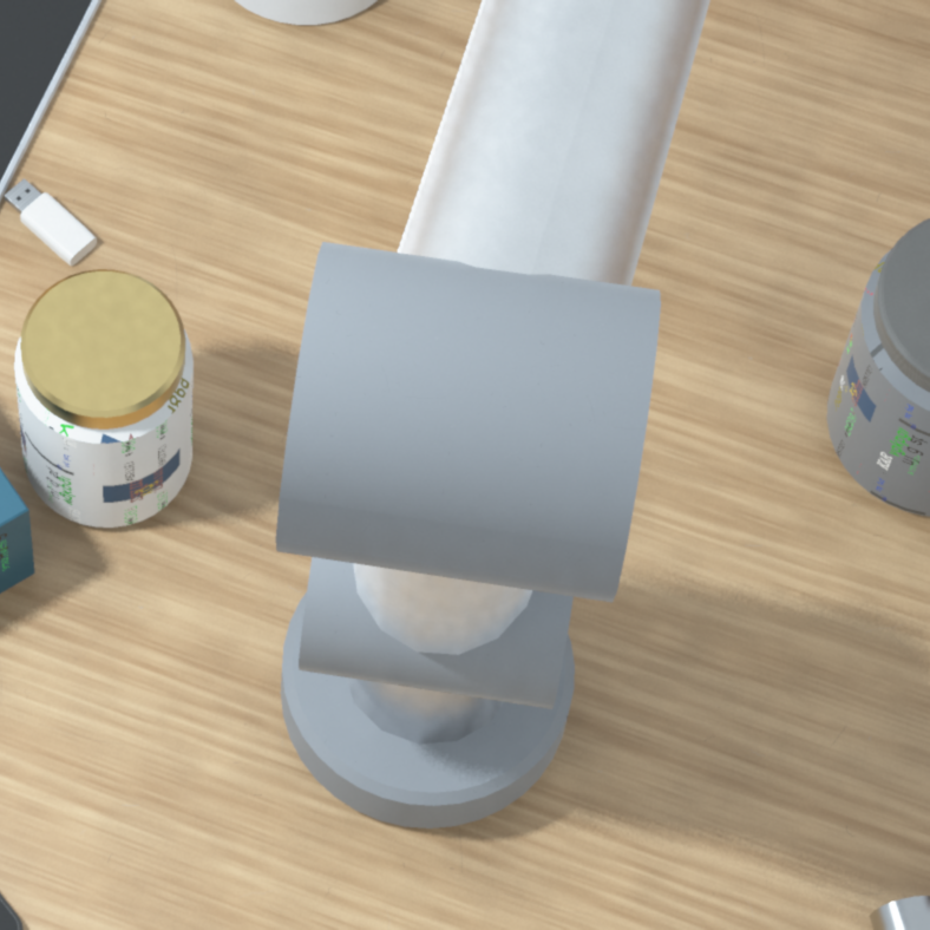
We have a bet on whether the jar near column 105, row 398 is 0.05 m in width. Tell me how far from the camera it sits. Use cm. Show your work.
Physical size ≈ 6.9 cm
Endpoints: (18, 398), (191, 398)
Size in pixels = 191 − 18 = 173 px
Focal length ≈ 3880 px
Distance from the camera = focal length × physical size / size in pixels = 3880 × 6.9 / 173 = 154.8 cm
